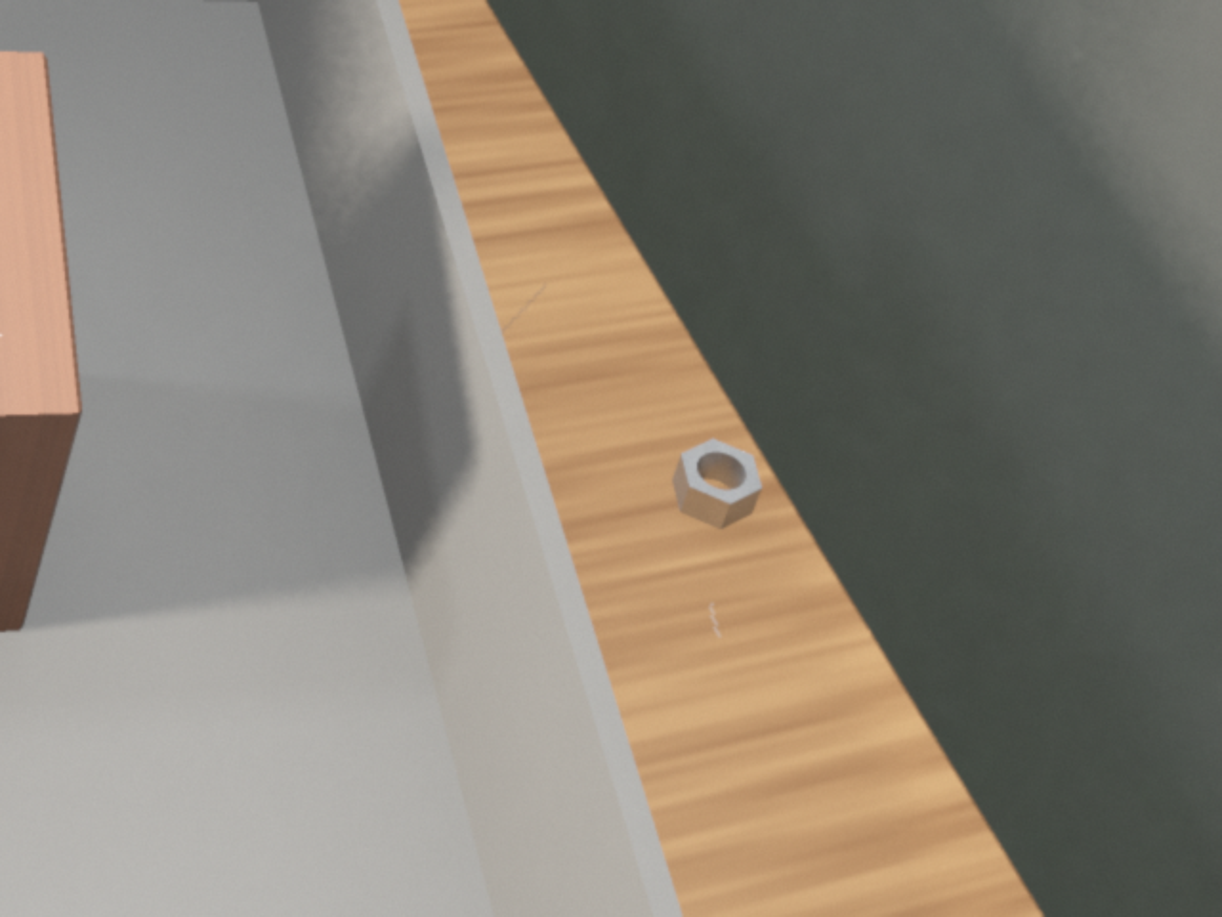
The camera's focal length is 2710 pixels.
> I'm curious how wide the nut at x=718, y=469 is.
18mm
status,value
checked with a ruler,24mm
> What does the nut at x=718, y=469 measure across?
24mm
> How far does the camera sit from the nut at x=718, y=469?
767mm
